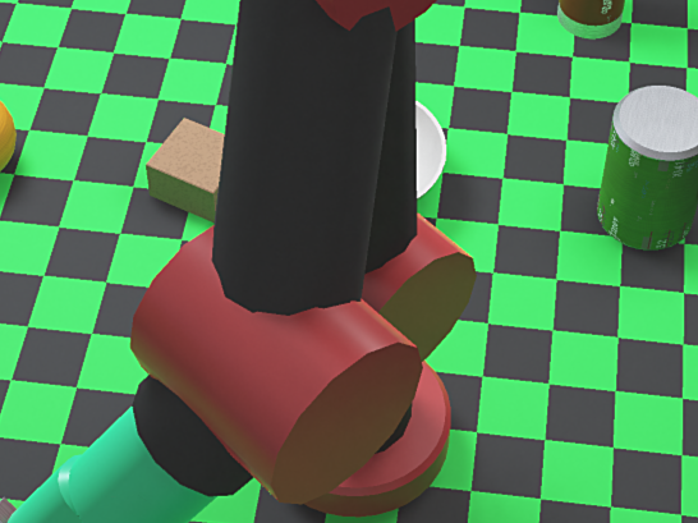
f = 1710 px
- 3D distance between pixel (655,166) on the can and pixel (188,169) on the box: 13.8 in
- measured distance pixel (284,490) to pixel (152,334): 3.9 in
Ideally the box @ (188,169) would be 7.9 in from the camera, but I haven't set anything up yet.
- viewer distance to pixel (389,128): 35.2 in
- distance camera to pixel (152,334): 32.9 in
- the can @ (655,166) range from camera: 48 in
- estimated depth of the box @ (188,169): 51.1 in
